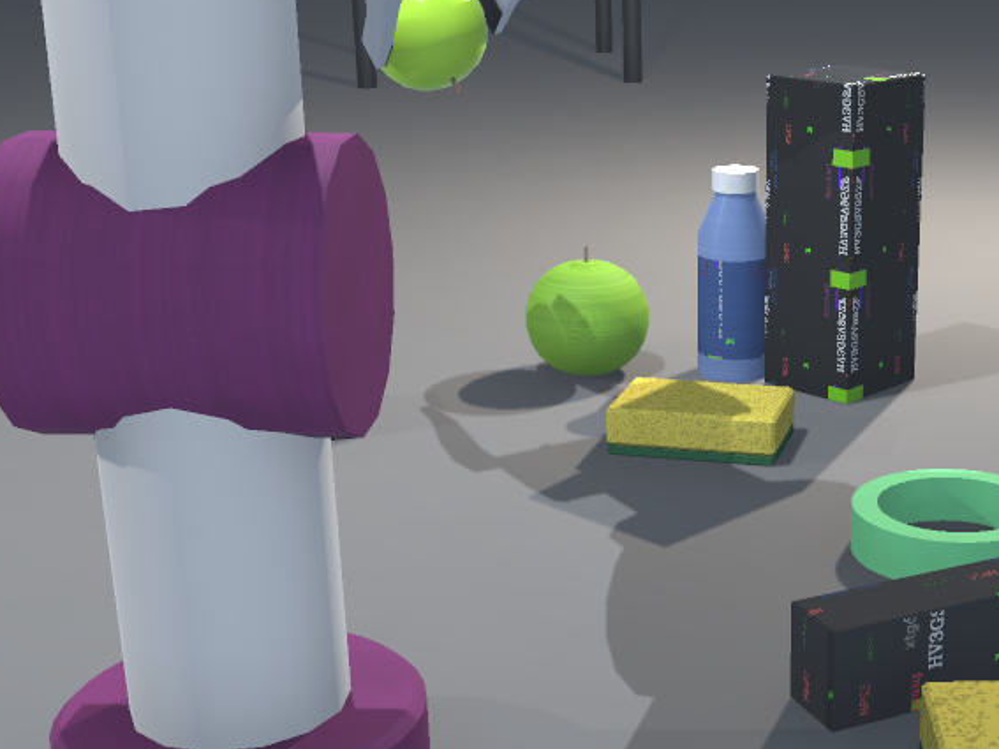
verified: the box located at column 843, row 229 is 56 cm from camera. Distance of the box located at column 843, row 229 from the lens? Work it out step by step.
Distance from the camera = 56.0 cm, as given
No estimate is needed, so the answer is 56.0 cm.
